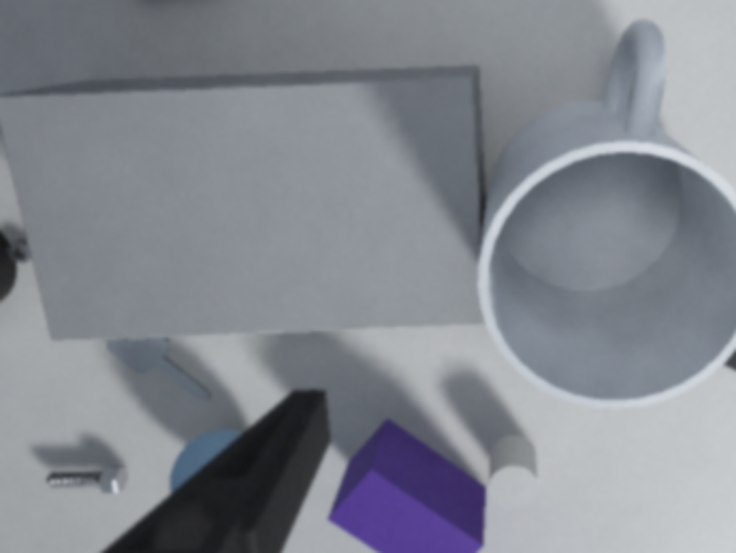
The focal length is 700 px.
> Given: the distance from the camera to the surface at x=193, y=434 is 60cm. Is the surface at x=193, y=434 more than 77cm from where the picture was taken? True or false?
false
